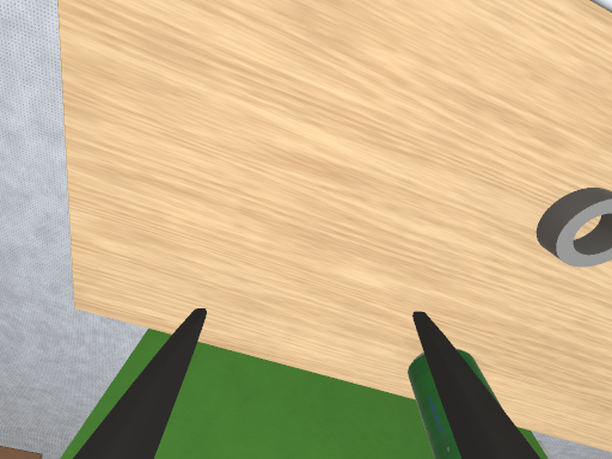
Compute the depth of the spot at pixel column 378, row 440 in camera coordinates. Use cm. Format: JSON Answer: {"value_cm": 52.8}
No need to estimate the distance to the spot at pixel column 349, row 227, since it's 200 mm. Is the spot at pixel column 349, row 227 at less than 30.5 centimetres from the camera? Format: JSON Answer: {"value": true}
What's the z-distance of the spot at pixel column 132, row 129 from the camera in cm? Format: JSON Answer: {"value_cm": 17.2}
